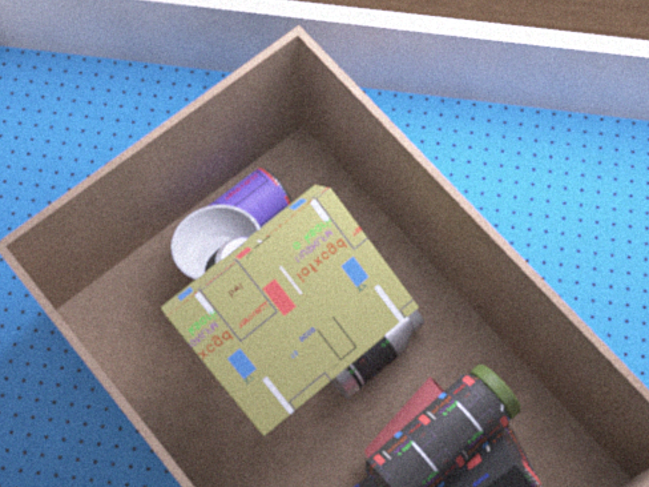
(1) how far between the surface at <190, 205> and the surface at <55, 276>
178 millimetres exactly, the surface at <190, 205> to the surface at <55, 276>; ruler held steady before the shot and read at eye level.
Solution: 178 millimetres
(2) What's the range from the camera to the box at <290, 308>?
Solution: 1006 millimetres
